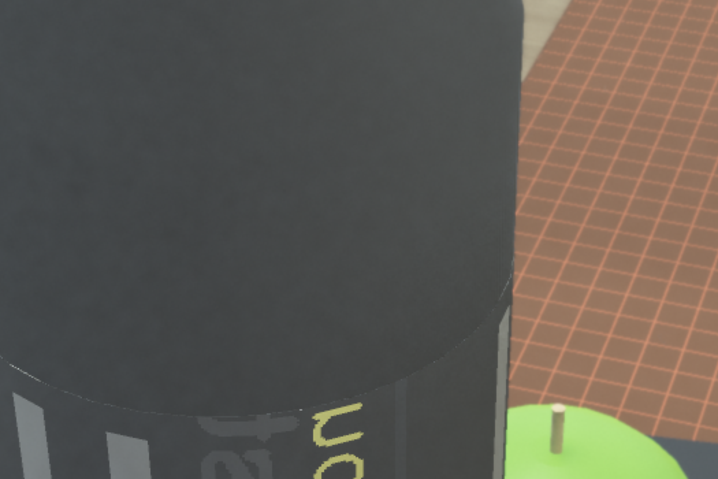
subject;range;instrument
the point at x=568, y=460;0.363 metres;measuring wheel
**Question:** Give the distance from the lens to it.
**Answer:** The answer is 0.363 metres.

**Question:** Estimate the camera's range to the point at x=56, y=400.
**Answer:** Depth: 0.238 metres.

